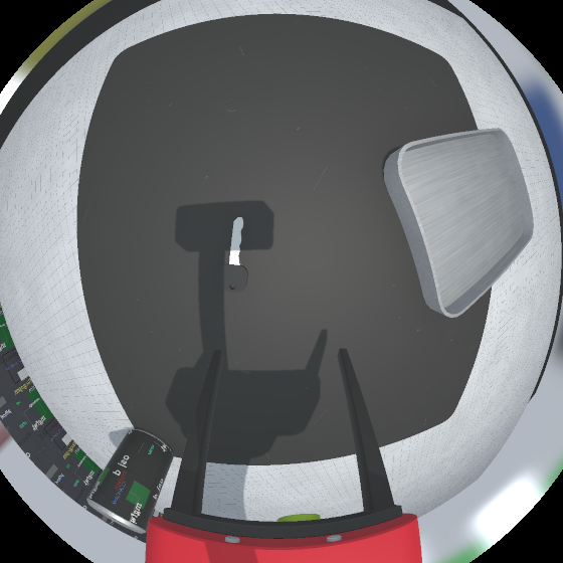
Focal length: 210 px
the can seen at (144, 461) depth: 127 millimeters
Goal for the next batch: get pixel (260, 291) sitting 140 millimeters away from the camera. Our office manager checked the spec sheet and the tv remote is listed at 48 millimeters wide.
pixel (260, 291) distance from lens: 143 millimeters
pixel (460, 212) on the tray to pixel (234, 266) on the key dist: 201 millimeters
